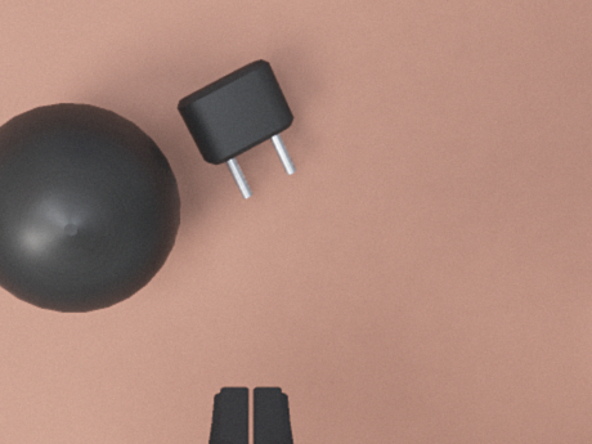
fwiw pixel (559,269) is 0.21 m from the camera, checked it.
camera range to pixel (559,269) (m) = 0.21
